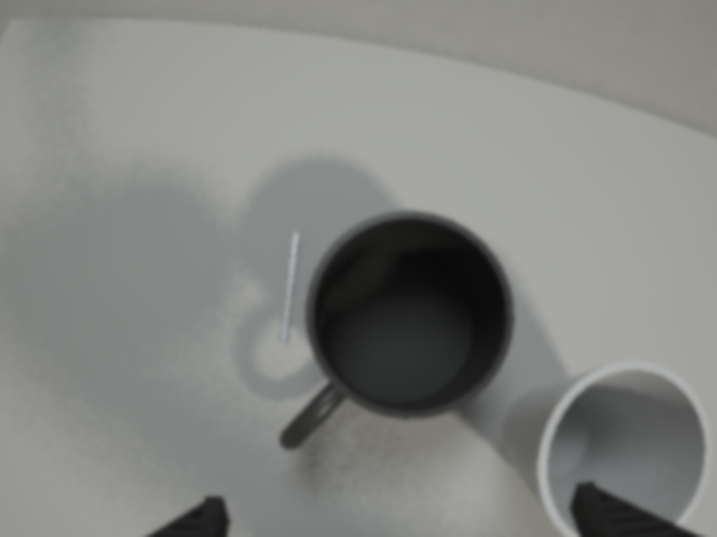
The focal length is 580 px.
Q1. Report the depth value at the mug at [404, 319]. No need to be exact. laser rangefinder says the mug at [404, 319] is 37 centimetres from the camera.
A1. 37 centimetres

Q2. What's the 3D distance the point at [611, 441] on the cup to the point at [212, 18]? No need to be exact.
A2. 165 centimetres

